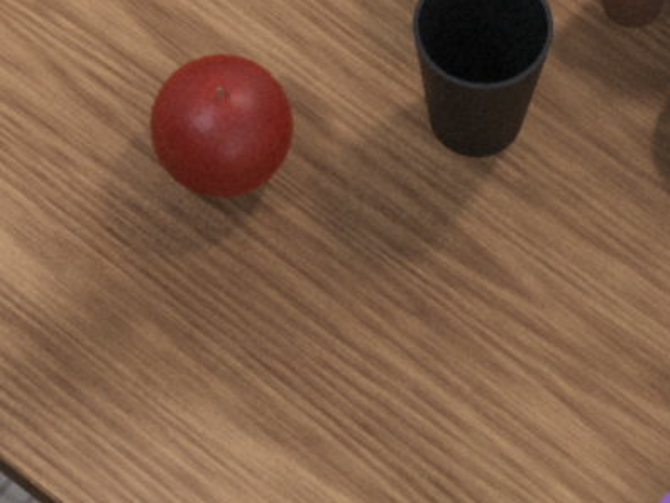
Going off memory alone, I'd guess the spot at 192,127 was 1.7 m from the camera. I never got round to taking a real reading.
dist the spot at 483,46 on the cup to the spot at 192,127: 0.18 m
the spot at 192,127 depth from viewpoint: 2.2 m
